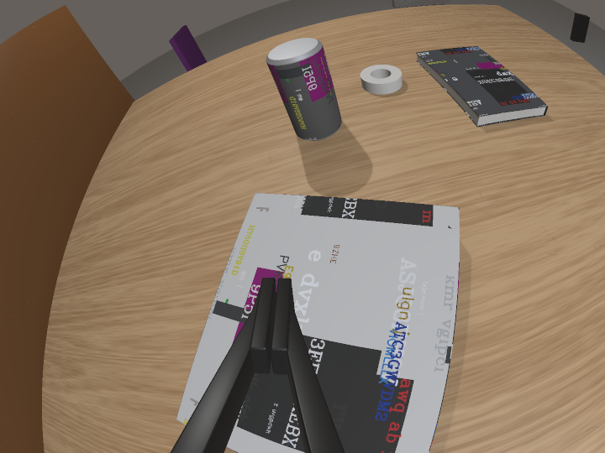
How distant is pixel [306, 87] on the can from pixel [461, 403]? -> It comes to 335 millimeters.
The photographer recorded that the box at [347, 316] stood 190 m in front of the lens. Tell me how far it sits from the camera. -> I think there's been a mix-up: it looks like 189 millimeters, not 190 m.
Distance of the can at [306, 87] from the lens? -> I'd say 272 millimeters.
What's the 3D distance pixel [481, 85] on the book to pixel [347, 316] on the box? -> About 366 millimeters.
